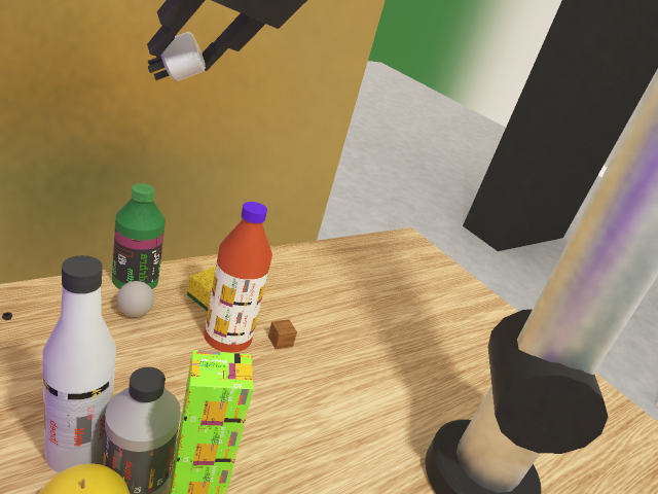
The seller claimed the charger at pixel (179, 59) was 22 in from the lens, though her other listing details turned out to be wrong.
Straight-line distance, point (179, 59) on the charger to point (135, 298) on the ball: 14 in.
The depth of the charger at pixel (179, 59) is 18 in.
